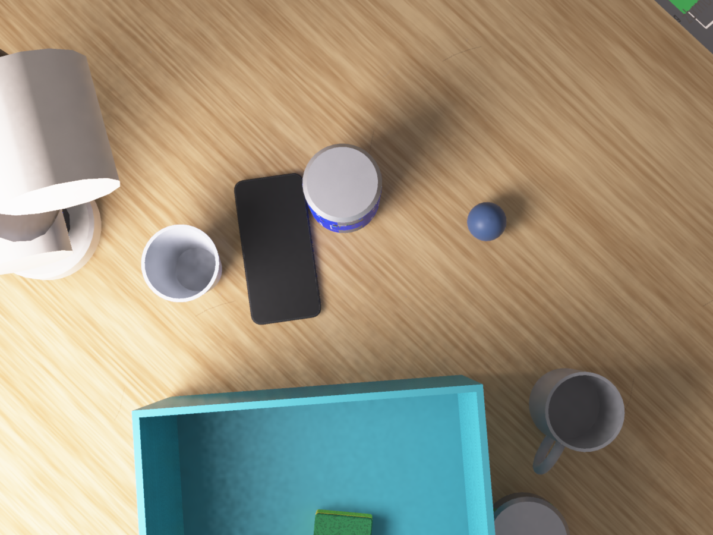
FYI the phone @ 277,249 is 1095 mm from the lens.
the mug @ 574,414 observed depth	1087 mm
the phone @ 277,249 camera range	1095 mm
